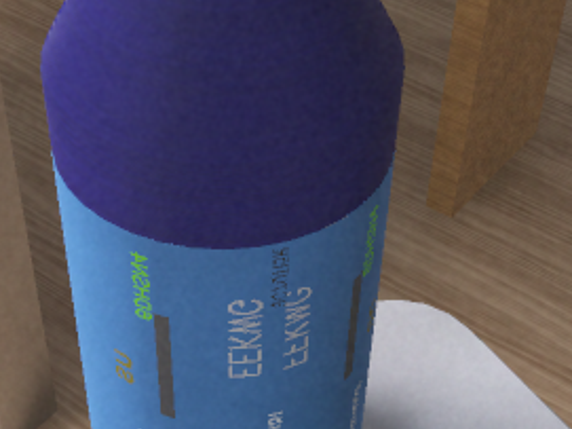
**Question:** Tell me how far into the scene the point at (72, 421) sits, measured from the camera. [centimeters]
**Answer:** 159.5 cm

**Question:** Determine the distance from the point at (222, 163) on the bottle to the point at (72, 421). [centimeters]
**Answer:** 146.4 cm

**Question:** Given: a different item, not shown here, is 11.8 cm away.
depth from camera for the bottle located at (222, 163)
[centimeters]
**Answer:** 18.8 cm

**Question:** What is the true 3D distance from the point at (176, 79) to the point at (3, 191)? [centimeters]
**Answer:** 116.2 cm

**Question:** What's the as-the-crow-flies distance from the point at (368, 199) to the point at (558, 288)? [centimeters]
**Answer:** 165.2 cm

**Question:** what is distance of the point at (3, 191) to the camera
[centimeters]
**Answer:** 130.8 cm

